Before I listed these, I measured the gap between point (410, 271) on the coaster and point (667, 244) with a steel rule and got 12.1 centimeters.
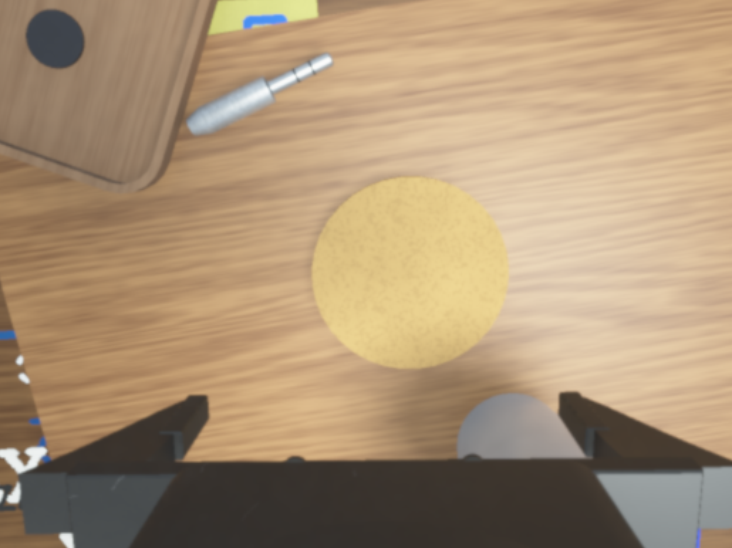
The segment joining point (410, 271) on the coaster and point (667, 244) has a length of 12.1 centimeters.
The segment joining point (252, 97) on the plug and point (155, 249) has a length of 8.4 centimeters.
